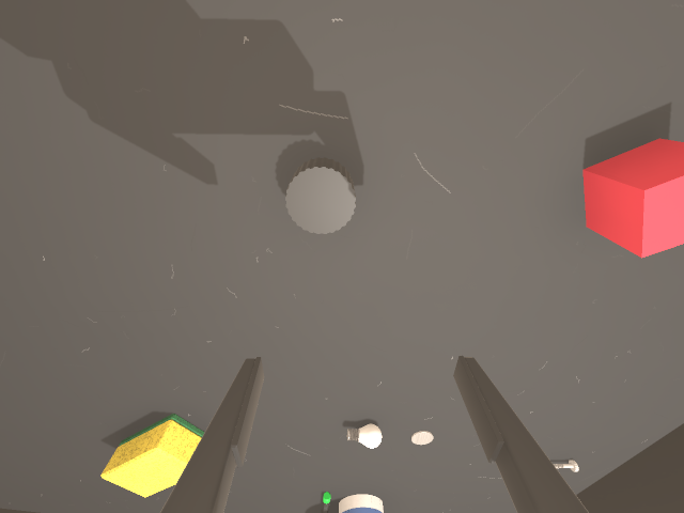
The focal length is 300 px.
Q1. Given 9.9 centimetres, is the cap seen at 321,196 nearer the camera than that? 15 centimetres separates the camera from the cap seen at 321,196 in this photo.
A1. No.

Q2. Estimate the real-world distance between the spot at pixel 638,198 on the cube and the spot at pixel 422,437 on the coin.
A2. About 26.1 centimetres.

